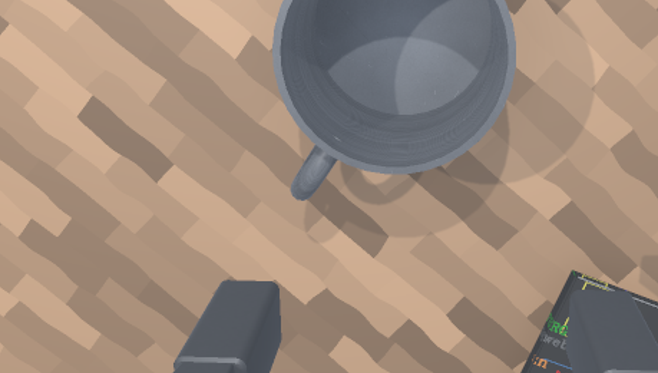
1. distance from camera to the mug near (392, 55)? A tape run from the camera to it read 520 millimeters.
520 millimeters
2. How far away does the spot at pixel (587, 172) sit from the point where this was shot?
533 millimeters
